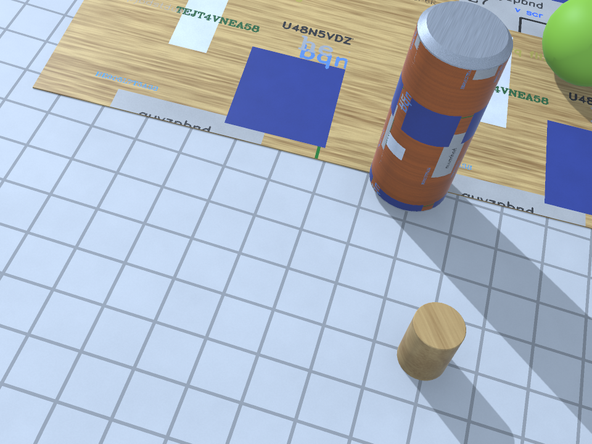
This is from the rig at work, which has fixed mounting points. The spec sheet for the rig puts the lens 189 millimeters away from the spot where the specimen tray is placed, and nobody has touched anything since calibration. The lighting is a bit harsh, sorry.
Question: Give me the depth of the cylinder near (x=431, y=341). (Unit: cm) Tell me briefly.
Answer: I'd estimate 43.5 centimetres.

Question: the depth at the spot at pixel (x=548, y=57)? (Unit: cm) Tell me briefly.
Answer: It's about 60.9 centimetres away.

